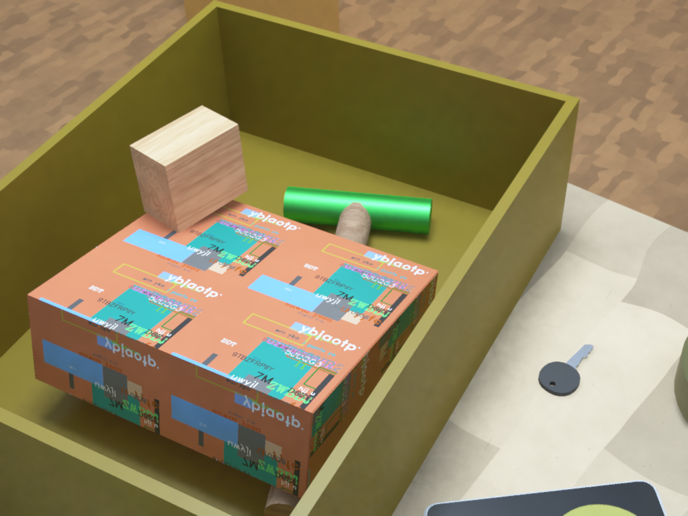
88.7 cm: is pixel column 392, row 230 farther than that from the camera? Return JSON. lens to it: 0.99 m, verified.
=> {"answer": true}
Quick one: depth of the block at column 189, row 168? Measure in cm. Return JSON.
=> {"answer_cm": 85}
